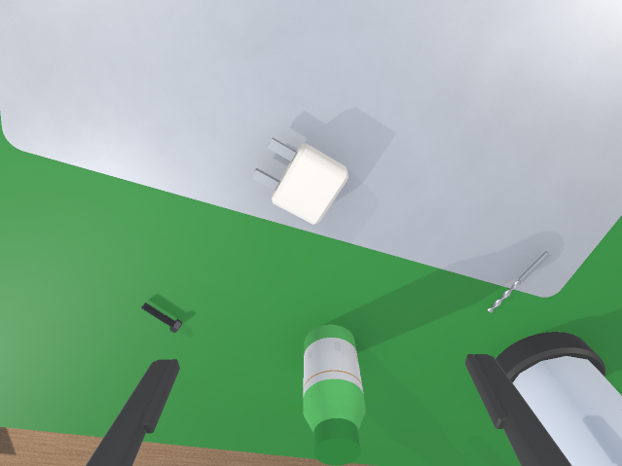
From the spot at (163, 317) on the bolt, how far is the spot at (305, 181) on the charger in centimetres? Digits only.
16.8
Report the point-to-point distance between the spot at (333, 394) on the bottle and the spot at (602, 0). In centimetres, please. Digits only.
27.7
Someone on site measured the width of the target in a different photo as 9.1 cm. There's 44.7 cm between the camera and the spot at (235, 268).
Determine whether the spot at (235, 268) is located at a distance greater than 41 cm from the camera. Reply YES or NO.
YES
